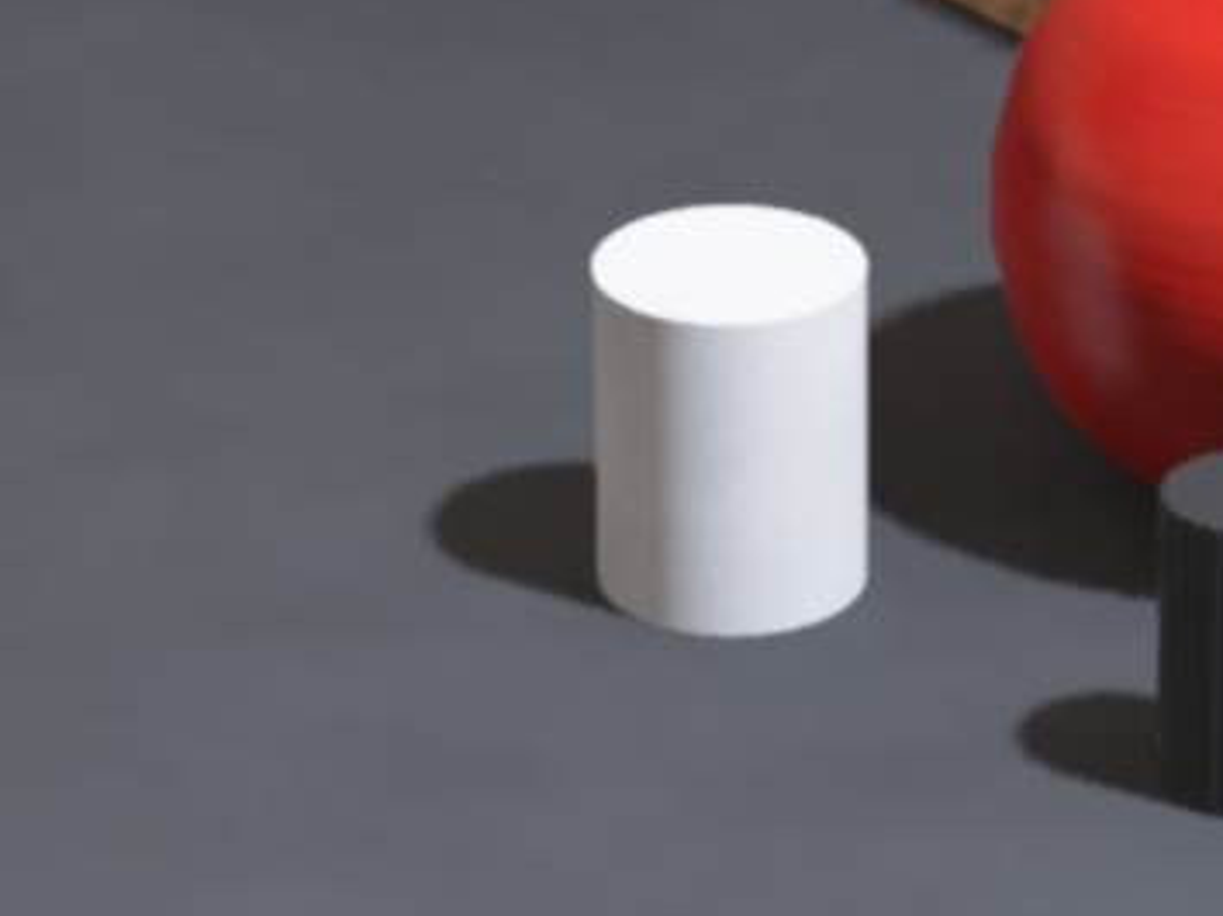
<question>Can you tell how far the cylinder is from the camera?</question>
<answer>89.7 centimeters.</answer>
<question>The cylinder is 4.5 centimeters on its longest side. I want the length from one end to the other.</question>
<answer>4.5 centimeters.</answer>
